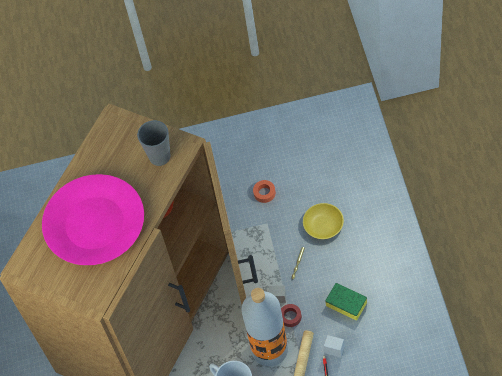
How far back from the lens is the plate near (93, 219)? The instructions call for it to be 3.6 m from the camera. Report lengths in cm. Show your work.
Real size ≈ 21.6 cm
Edge pixels: (46, 243), (139, 196)
Apparent size = √((139 - 46)² + (243 - 196)²) = 104 px
Focal length ≈ 1310 px
Distance from the camera = focal length × real size / apparent size = 1310 × 21.6 / 104 = 272.1 cm
